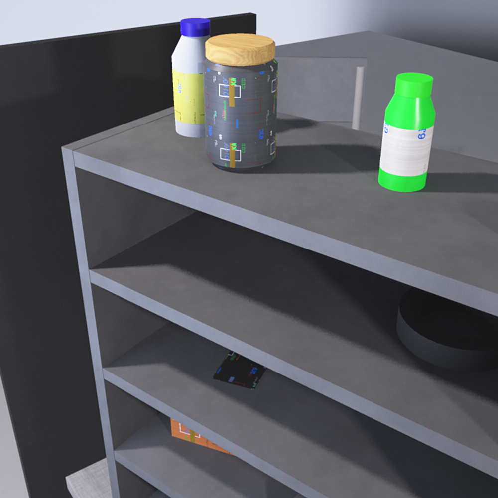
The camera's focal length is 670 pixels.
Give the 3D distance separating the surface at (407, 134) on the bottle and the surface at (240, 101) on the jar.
148 millimeters.

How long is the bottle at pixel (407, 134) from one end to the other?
101 millimeters.

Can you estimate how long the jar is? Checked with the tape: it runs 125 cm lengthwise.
I think there's been a mix-up: it looks like 125 millimeters, not 125 cm.

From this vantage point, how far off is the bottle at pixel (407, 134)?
567 millimeters.

